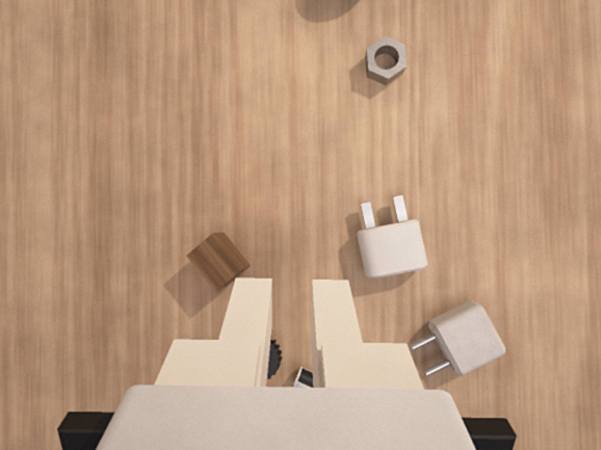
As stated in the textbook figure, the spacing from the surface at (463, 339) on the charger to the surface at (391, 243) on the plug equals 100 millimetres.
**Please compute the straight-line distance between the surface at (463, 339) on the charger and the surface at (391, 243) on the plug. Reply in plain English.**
Straight line: 100 millimetres.

